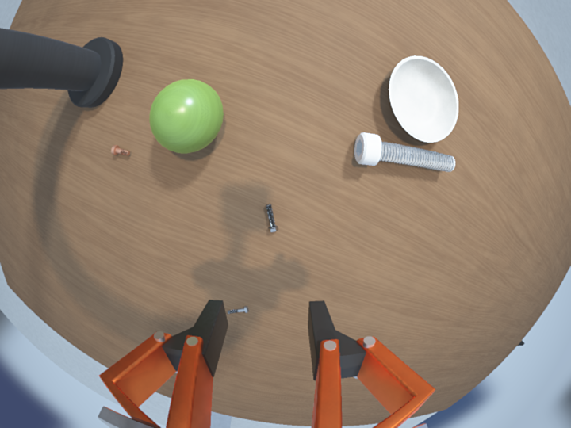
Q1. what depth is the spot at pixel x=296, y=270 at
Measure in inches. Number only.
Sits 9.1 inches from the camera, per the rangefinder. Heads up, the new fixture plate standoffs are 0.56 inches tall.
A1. 9.1

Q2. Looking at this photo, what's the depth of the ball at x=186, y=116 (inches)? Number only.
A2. 5

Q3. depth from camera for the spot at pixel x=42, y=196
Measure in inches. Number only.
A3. 7.5

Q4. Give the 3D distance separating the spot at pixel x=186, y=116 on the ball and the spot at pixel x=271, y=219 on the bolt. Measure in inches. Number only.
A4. 4.5

